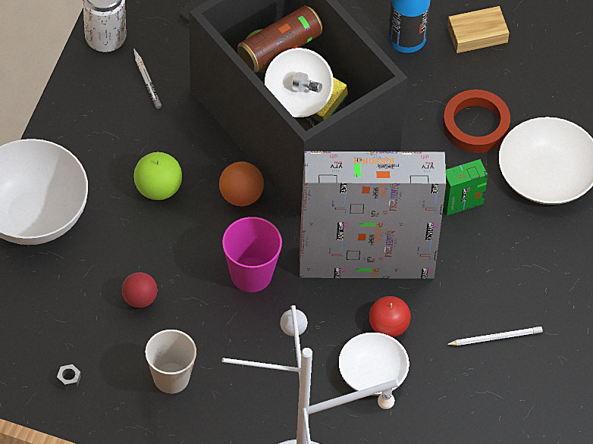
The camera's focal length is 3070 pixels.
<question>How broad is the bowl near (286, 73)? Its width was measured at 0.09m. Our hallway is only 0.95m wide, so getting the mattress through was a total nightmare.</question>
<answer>0.09m</answer>
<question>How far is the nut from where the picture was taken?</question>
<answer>4.43m</answer>
